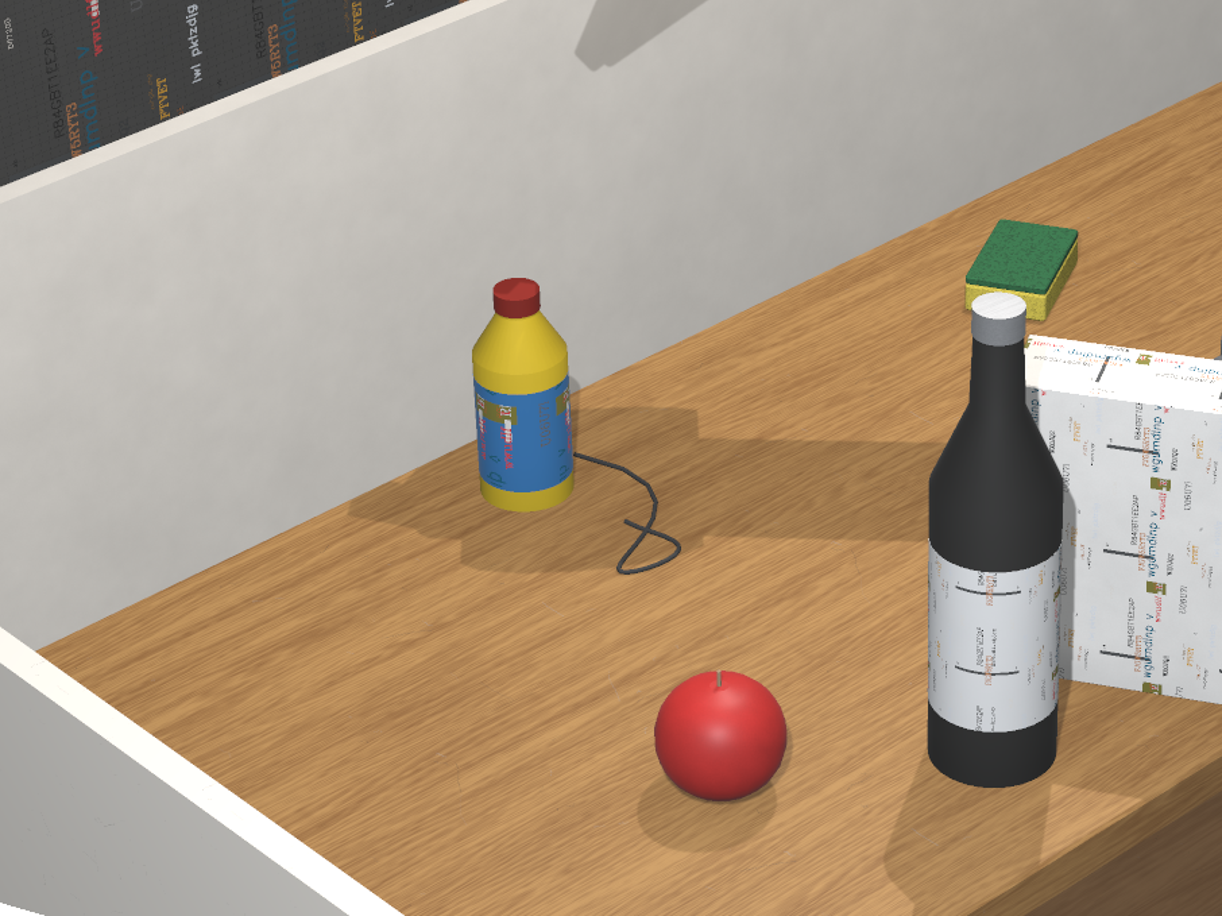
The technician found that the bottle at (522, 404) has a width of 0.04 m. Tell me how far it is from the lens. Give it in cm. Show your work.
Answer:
Actual span ≈ 4.0 cm (your figure)
Edge pixels: (475, 397), (568, 392)
Span in pixels = √((568 - 475)² + (397 - 392)²) = 93 px
Focal length ≈ 3980 px
Distance from the camera = focal length × actual span / span in pixels = 3980 × 4.0 / 93 = 171.2 cm
